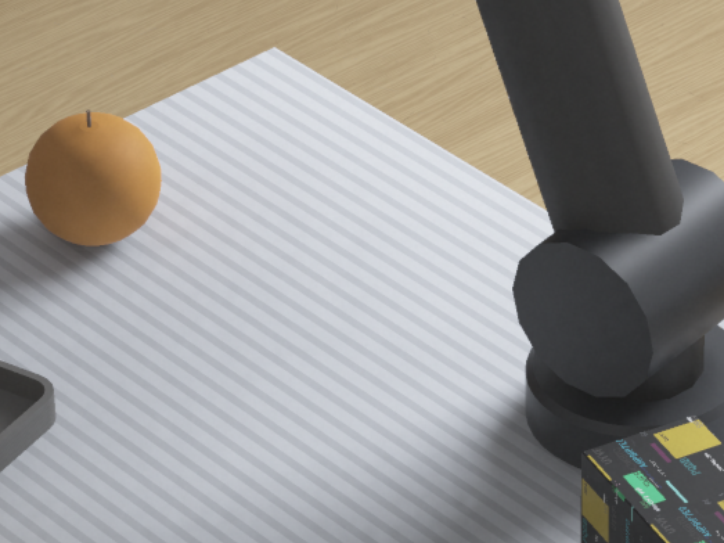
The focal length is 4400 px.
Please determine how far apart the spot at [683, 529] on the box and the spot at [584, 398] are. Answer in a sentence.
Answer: It comes to 17 centimetres.
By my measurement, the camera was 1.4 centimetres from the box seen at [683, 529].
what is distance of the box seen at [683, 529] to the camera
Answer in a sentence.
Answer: Roughly 217 centimetres. The 1.4 centimetres figure must have the wrong number or unit.
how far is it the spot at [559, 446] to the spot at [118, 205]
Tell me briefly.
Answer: Looks like 31 centimetres.
